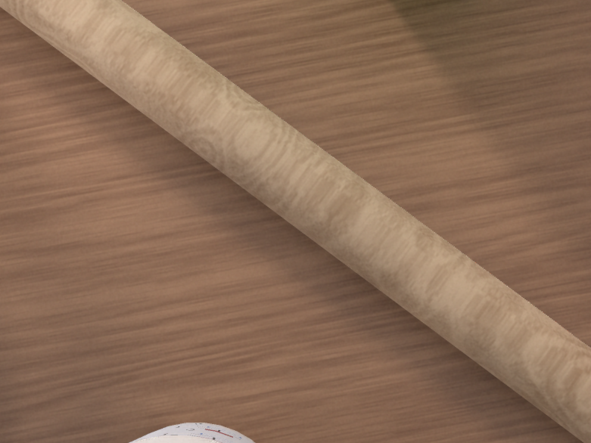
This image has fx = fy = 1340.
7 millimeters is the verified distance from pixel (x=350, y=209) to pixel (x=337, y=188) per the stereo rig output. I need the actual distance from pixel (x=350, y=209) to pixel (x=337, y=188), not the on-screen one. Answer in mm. It's 7 millimeters.
